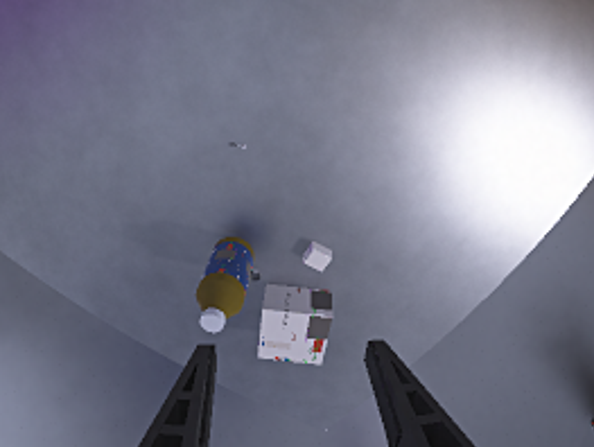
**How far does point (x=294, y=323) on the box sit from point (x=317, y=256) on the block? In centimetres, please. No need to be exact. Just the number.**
11

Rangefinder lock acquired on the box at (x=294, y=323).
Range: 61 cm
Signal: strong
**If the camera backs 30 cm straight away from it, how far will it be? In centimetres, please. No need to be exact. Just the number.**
91

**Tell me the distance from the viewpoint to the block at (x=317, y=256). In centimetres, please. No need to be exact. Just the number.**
60

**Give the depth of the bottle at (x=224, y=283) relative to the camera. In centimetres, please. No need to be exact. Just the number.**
51

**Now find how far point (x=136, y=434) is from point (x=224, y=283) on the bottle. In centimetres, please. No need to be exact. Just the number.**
215

